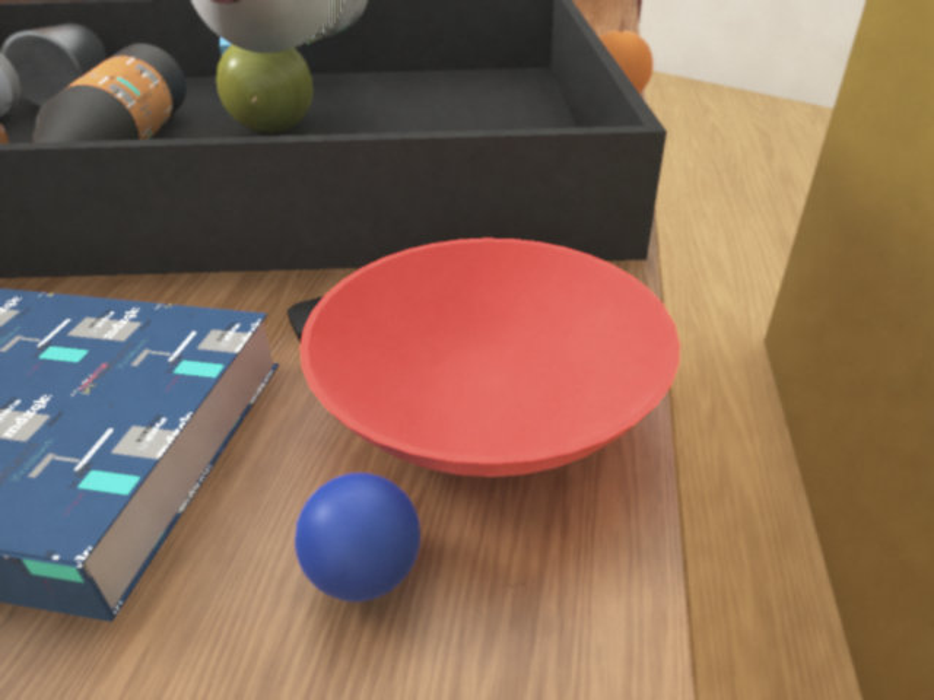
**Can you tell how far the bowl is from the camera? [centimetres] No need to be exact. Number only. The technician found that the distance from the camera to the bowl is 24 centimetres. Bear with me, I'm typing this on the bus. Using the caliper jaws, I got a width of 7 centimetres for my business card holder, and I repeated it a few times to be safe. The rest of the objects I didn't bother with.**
24

